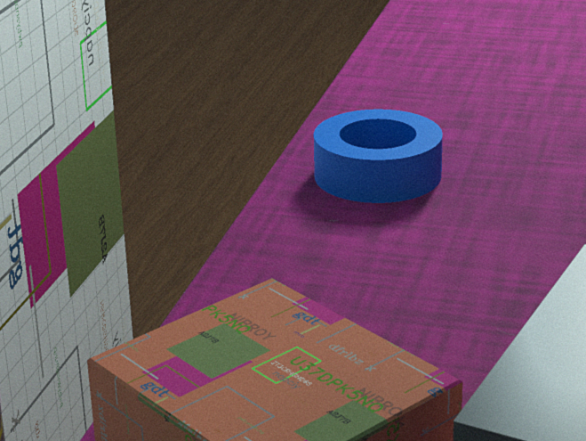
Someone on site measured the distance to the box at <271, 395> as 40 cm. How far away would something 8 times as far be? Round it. 320 cm
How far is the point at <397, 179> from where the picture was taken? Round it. 57 cm
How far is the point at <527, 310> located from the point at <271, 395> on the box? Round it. 13 cm
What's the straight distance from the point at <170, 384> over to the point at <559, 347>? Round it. 13 cm
